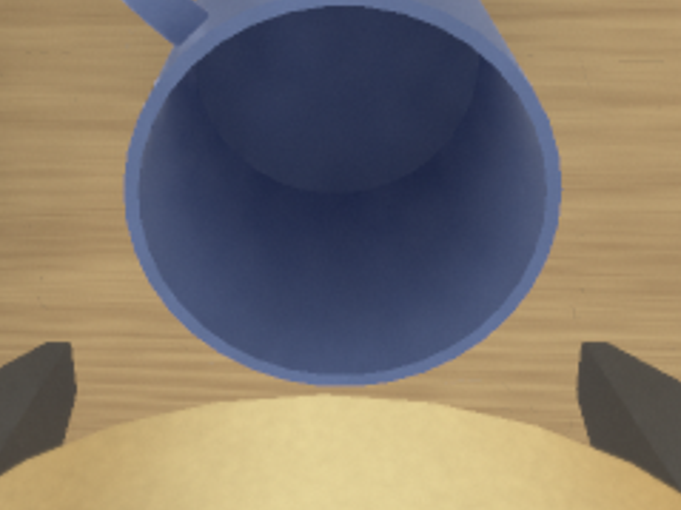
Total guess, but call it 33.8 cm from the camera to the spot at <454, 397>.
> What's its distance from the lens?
Estimated at 34.6 cm.
